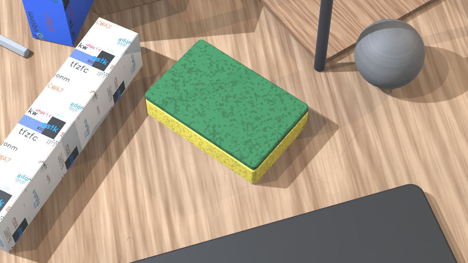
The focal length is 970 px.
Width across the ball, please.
roughly 2.2 inches
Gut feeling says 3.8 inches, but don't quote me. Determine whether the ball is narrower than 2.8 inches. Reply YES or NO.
YES
